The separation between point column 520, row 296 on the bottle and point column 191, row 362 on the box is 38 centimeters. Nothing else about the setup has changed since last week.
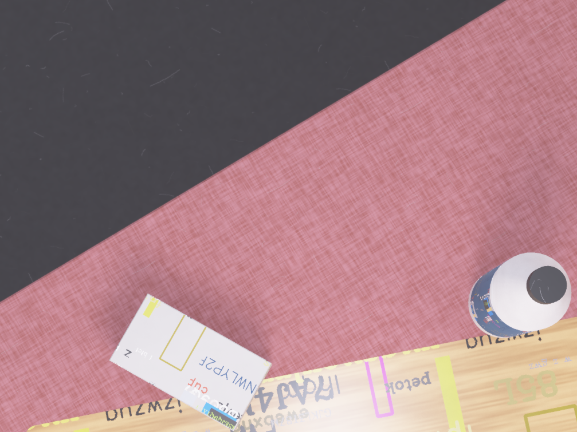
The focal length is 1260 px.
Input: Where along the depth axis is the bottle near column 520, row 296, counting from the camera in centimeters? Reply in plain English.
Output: In camera coordinates, the bottle near column 520, row 296 has a depth of 130.8 centimeters.
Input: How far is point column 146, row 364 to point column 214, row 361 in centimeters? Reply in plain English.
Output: From point column 146, row 364 to point column 214, row 361 it is 7.7 centimeters.
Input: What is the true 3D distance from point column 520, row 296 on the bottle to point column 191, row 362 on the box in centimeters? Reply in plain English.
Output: Between point column 520, row 296 on the bottle and point column 191, row 362 on the box, the distance is 38 centimeters.
